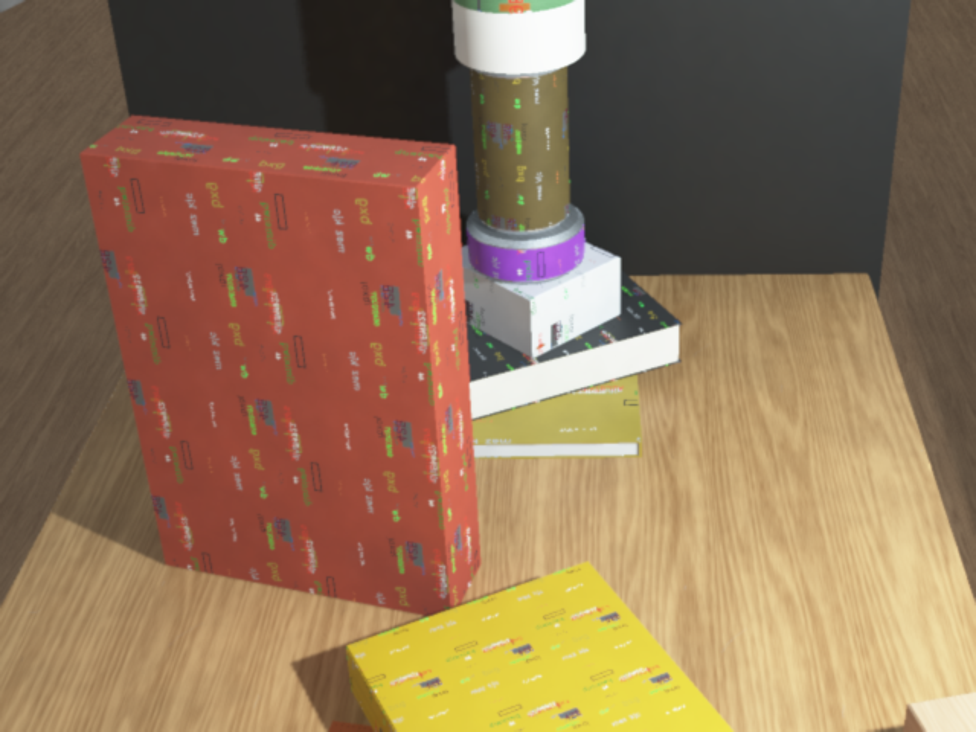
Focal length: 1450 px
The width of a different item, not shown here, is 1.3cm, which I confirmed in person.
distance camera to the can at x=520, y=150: 98cm
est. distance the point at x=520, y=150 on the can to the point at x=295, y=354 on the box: 26cm
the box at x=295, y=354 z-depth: 81cm
